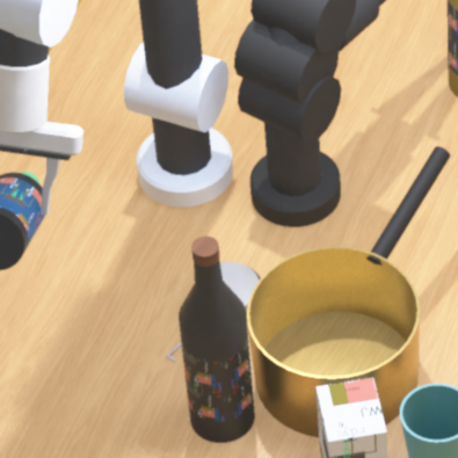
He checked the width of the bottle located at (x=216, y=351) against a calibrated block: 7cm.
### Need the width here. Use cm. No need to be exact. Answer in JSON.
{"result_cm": 7}

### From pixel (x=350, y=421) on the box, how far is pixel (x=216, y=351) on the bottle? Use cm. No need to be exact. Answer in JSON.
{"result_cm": 16}

